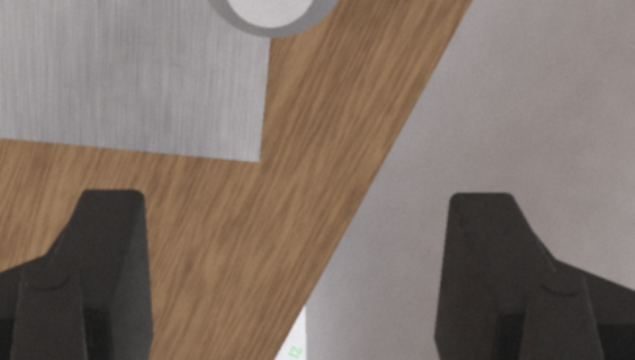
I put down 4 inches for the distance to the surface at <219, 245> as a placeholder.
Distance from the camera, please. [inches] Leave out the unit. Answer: 17
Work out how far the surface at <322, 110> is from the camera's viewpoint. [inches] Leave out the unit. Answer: 16
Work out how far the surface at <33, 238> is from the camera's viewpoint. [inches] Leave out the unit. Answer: 17
